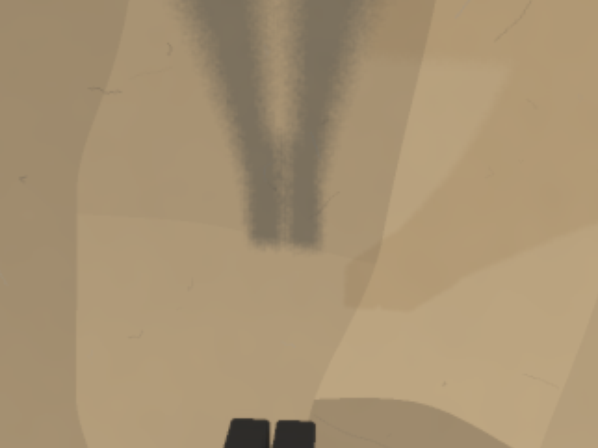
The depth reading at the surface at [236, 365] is 0.138 m.
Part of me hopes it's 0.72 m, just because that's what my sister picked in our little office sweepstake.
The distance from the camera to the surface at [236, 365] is 0.138 m.
